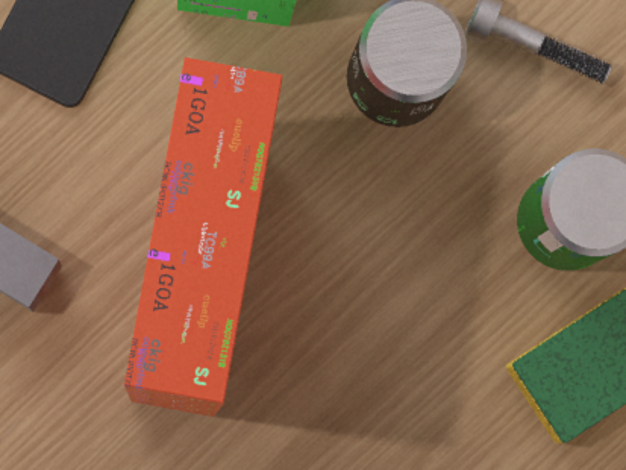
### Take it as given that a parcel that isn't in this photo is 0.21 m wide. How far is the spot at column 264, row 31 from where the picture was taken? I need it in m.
About 1.73 m.

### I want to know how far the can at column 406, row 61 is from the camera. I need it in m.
About 1.61 m.

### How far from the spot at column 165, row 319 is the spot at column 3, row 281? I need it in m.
About 0.28 m.

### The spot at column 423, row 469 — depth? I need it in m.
About 1.71 m.

